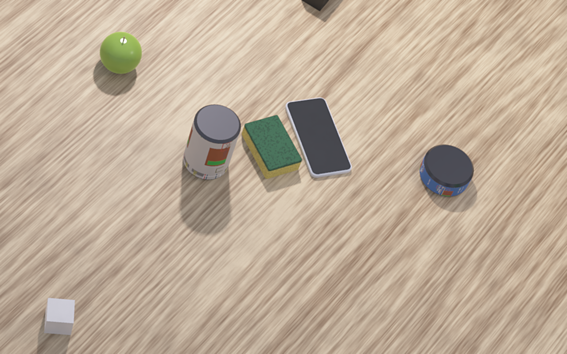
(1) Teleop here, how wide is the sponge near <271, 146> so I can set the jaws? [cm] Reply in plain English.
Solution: Width-wise, the sponge near <271, 146> comes in at 7 cm.
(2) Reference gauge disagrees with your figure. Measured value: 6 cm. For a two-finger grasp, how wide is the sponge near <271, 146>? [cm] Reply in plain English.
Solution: Width-wise, the sponge near <271, 146> comes in at 6 cm.
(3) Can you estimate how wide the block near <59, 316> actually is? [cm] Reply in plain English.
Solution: The width across the block near <59, 316> works out to 4 cm.
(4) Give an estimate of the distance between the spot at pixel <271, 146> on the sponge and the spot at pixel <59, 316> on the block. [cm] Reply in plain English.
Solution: In the real scene, the spot at pixel <271, 146> on the sponge and the spot at pixel <59, 316> on the block are separated by 42 cm, point to point.
